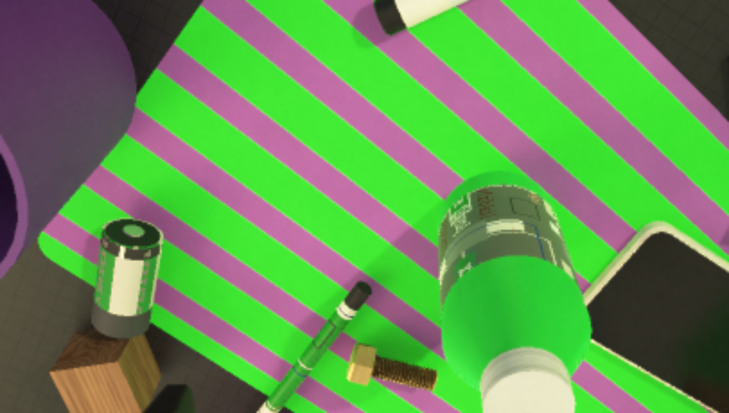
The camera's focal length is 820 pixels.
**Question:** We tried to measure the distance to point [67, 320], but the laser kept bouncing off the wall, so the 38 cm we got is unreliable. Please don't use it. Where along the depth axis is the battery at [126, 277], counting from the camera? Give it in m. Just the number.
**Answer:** 0.371

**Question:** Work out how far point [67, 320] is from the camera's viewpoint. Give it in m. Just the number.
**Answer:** 0.415

